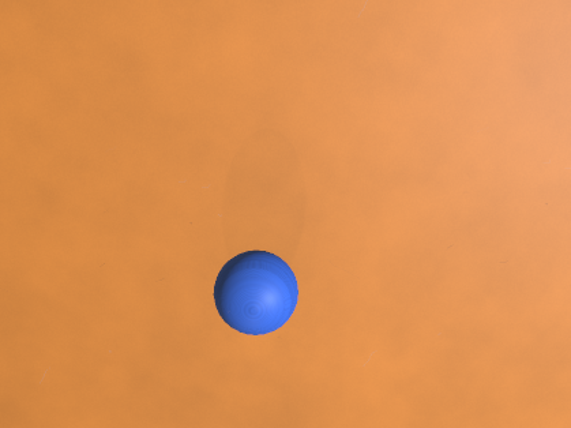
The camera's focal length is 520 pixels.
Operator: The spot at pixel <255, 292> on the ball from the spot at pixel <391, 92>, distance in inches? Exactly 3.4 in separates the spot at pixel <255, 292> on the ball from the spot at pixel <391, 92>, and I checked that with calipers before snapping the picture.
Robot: 3.4 in
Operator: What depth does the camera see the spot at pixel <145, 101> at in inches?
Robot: 7.5 in
